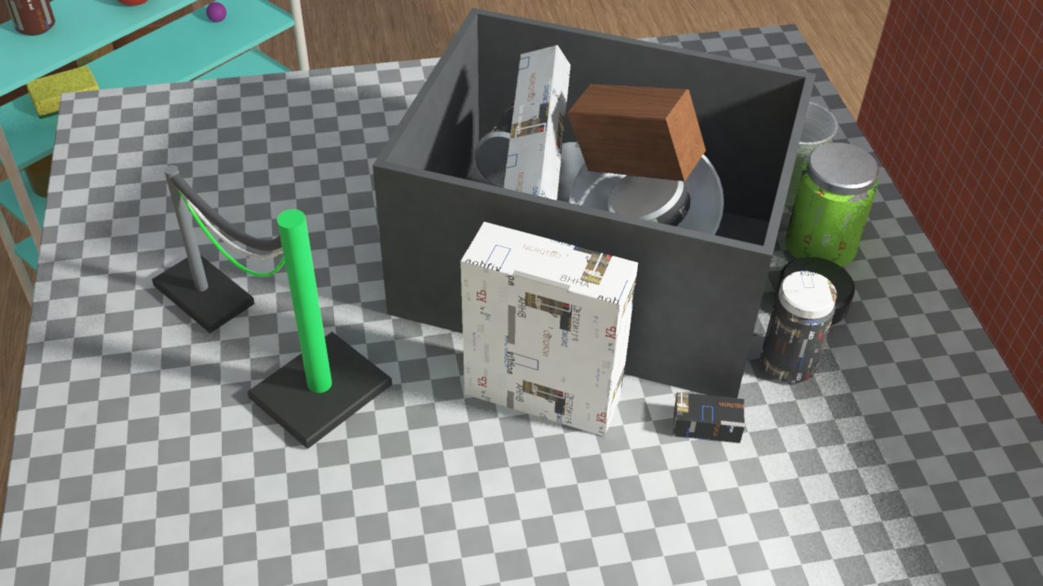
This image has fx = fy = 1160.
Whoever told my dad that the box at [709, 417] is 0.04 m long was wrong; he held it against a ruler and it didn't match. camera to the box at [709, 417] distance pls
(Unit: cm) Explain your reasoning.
Physical size ≈ 7.1 cm
Edge pixels: (674, 414), (744, 421)
Apparent size = sqrt((744 - 674)^2 + (421 - 414)^2) = 70 px
Depth = focal length * physical size / apparent size = 1160 * 7.1 / 70 = 117.7 cm
